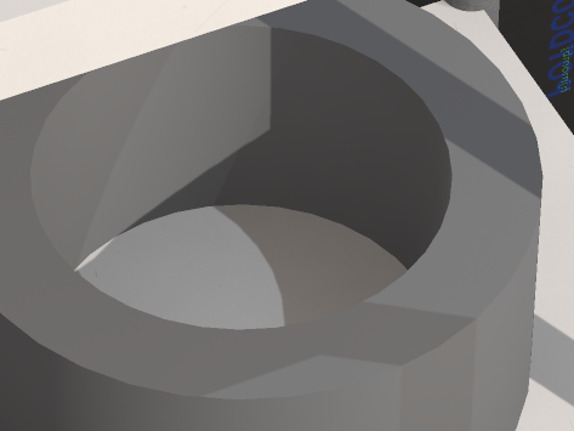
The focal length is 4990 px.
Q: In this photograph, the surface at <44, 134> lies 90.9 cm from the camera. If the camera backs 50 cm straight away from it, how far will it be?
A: 140.9 cm
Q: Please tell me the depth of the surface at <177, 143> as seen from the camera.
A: about 94.5 cm
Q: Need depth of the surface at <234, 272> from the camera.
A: about 94.8 cm
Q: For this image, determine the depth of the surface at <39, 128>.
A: about 90.7 cm
